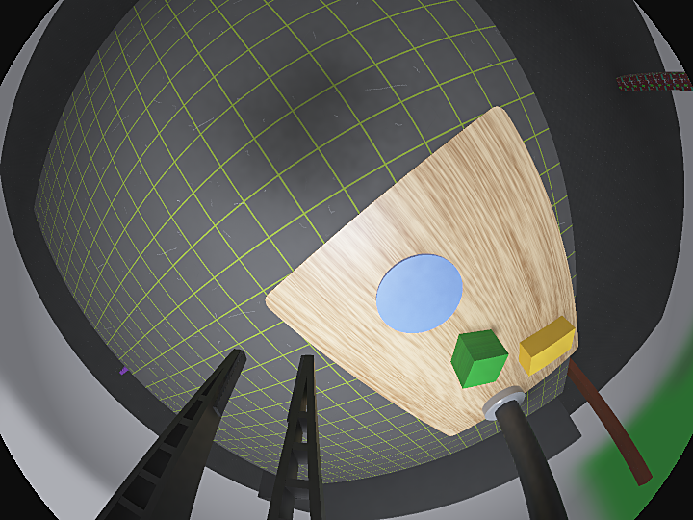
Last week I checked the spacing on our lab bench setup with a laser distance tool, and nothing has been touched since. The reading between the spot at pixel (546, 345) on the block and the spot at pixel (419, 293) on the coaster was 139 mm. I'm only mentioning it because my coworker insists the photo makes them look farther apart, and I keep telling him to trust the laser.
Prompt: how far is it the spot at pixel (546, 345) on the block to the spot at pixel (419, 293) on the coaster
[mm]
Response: 139 mm

